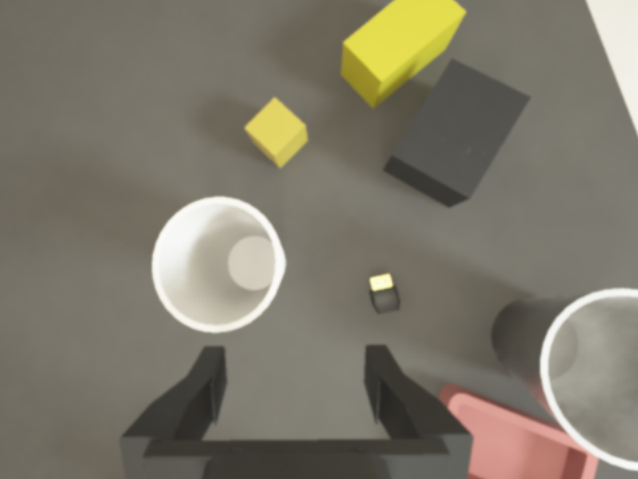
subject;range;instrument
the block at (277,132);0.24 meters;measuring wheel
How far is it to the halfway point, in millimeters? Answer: 120 mm
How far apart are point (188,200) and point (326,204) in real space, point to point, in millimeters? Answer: about 117 mm
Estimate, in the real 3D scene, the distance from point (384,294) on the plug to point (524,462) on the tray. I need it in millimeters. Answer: about 145 mm
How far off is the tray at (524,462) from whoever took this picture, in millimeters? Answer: about 252 mm
